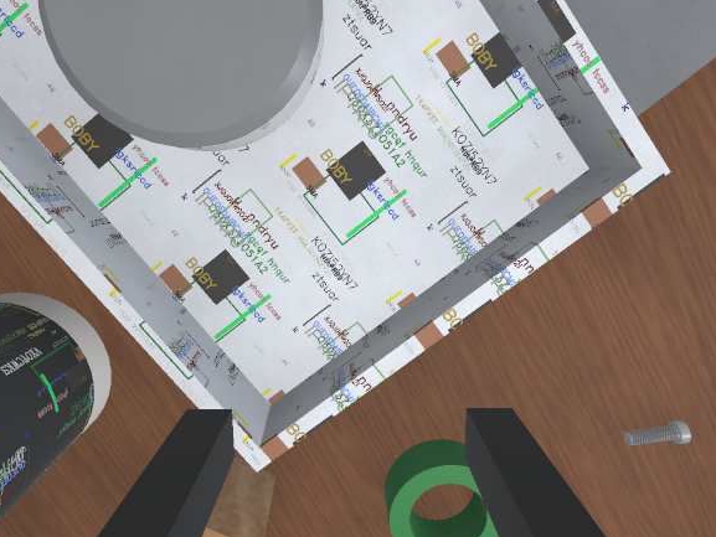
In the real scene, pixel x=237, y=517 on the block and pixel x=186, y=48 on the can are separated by 16cm, point to point.
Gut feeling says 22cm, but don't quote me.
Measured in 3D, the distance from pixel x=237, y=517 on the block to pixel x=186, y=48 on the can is 16cm.
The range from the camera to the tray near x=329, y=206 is 19cm.
